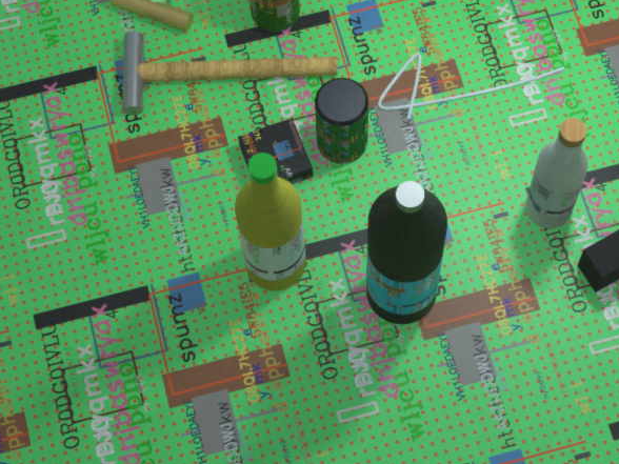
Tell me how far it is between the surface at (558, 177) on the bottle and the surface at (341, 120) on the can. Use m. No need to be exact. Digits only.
0.3
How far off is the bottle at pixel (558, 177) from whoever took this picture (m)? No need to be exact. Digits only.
1.8
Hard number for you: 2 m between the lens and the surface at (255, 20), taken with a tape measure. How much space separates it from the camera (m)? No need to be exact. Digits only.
2
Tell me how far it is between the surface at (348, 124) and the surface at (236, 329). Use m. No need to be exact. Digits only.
0.3
